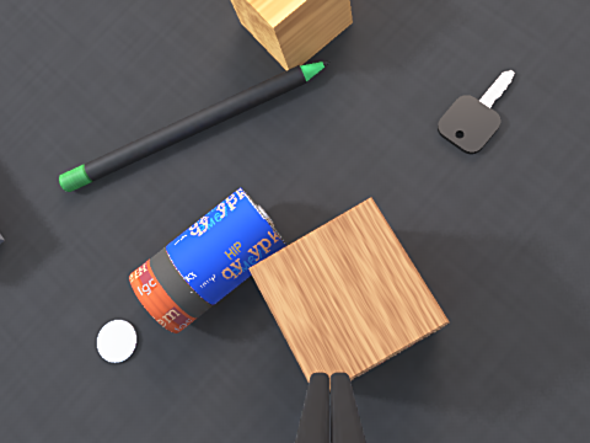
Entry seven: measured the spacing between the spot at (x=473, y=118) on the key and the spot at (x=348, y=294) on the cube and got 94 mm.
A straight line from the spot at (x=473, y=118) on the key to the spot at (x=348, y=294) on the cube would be 94 mm long.
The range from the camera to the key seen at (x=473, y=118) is 212 mm.
